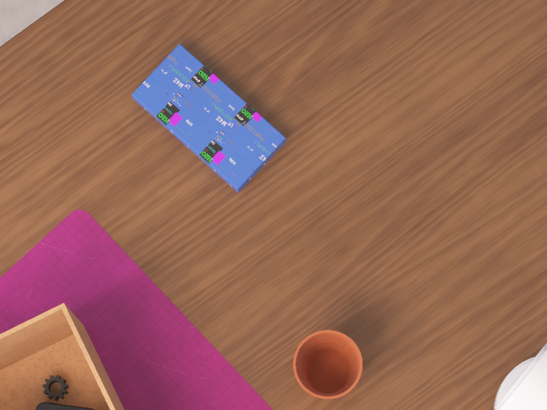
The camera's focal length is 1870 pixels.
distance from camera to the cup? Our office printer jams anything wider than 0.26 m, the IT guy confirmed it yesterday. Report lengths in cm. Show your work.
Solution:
Real size ~ 7.8 cm
Edge pixels: (293, 364), (362, 364)
Apparent size = 362 - 293 = 69 px
Depth = focal length * real size / apparent size = 1870 * 7.8 / 69 = 211.4 cm
